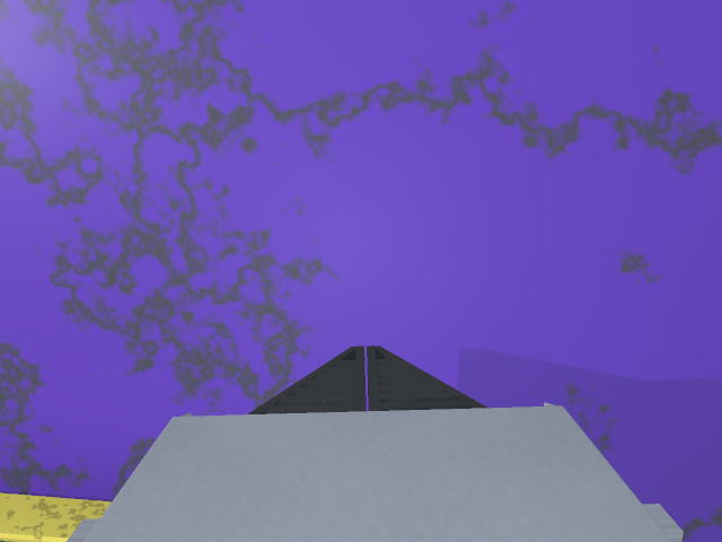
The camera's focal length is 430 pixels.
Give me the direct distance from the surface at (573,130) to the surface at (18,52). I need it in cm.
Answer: I'd say 16.9 centimeters.
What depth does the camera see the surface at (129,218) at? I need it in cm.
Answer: The surface at (129,218) sits about 13.9 centimeters away.
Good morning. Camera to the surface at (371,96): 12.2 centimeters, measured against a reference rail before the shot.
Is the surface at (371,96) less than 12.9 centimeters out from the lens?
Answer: yep
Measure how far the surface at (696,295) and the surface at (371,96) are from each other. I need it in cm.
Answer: Straight line: 12.2 centimeters.
